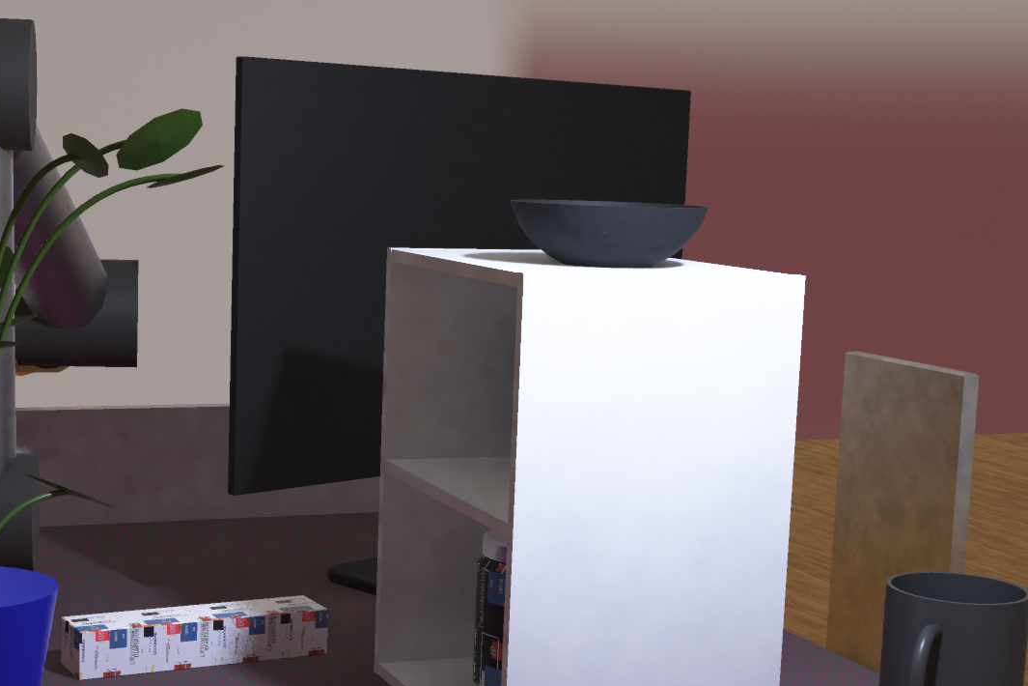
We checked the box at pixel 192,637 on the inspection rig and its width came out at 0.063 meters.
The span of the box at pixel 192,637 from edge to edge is 0.063 meters.
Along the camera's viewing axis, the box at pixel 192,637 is 1.769 meters out.
